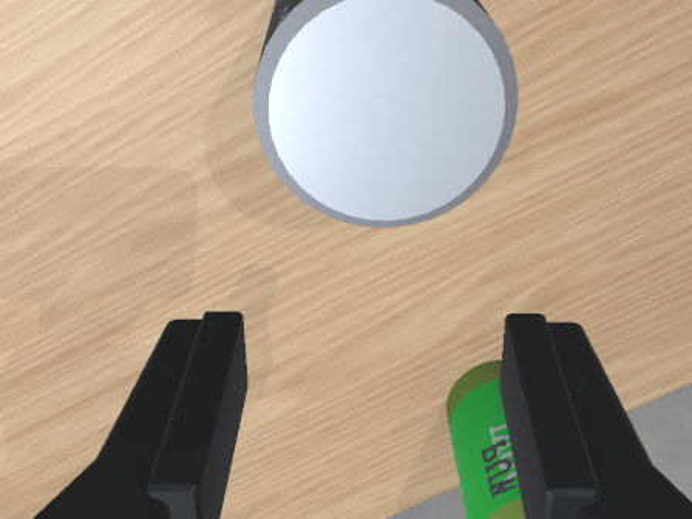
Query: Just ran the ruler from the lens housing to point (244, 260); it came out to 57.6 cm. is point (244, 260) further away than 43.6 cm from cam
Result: Yes.
